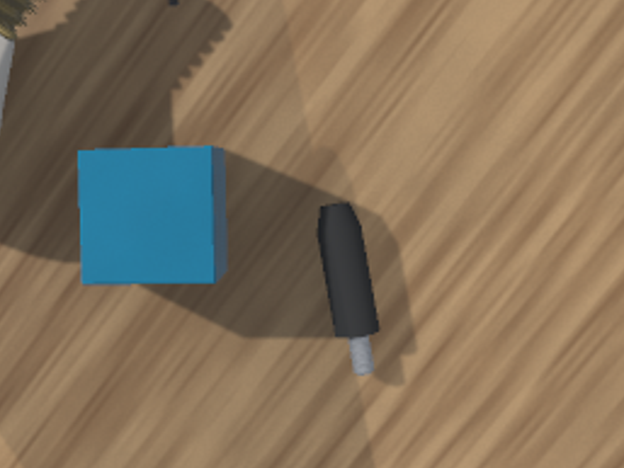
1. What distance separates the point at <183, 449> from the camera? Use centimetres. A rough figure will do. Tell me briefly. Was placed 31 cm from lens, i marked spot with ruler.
It's 31 cm away.
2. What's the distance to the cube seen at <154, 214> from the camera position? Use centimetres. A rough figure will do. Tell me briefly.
27 cm from the camera.
